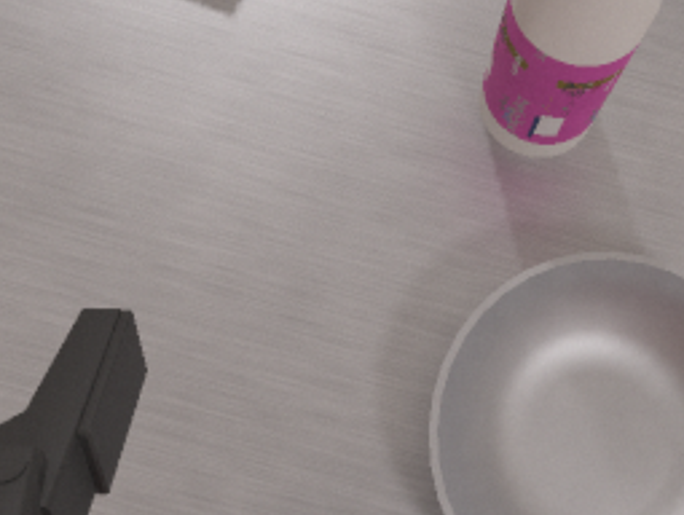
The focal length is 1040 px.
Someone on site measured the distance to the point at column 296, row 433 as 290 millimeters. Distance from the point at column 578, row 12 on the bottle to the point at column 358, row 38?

about 102 millimeters

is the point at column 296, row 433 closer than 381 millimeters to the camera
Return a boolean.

true

